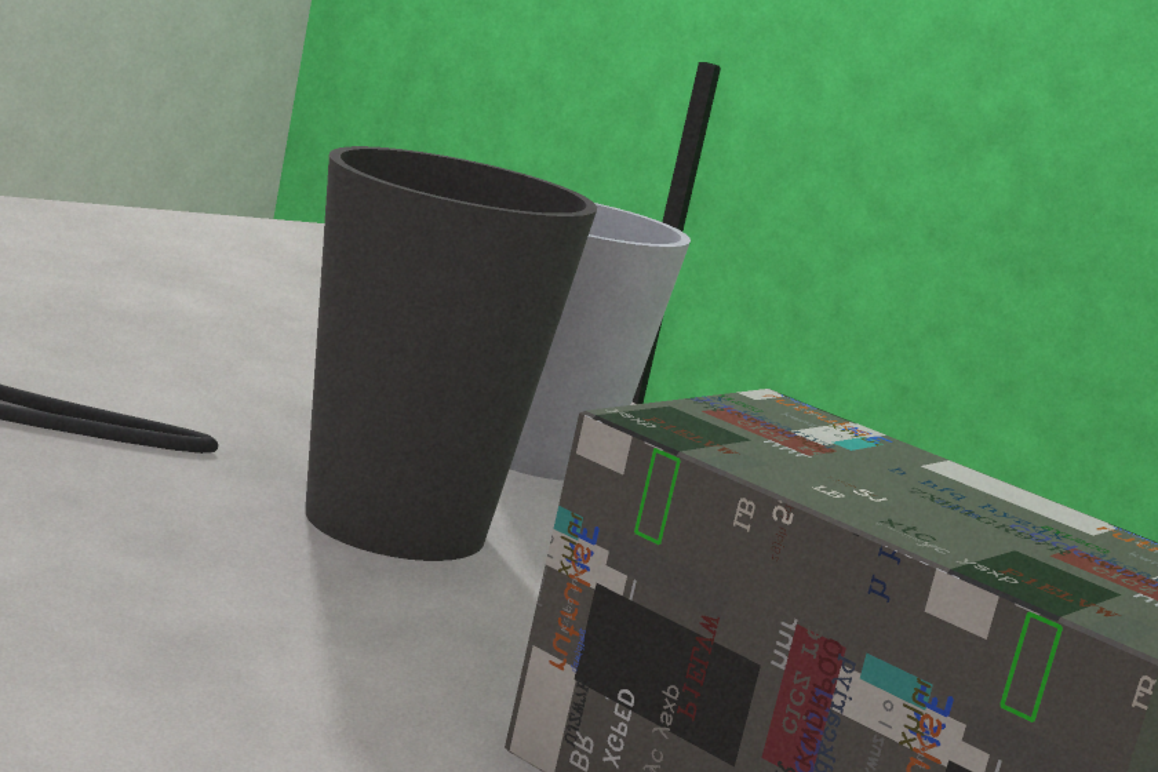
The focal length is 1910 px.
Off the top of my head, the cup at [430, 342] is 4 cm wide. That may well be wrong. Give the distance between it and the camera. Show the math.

True size ≈ 6.1 cm
Opposite edges: (317, 337), (540, 379)
Apparent size = √((540 − 317)² + (379 − 337)²) = 227 px
Depth = focal length × true size / apparent size = 1910 × 6.1 / 227 = 51.3 cm
